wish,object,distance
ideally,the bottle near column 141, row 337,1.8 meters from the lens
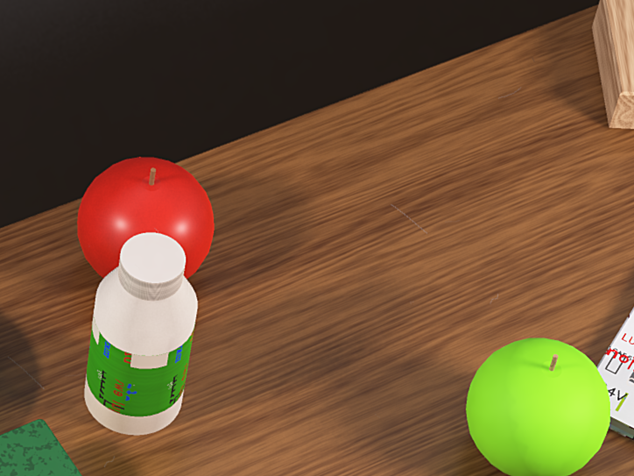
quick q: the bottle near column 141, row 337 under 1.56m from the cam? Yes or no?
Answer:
yes
